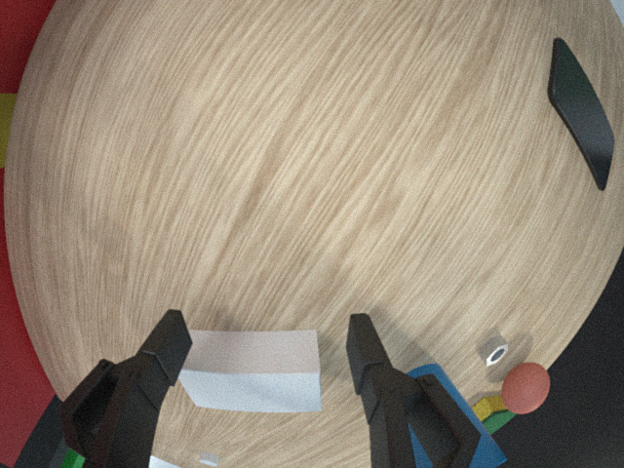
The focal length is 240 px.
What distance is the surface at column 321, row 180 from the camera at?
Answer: 113 mm
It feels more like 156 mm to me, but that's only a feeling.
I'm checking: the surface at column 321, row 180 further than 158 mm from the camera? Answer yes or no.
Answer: no
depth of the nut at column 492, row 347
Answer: 157 mm
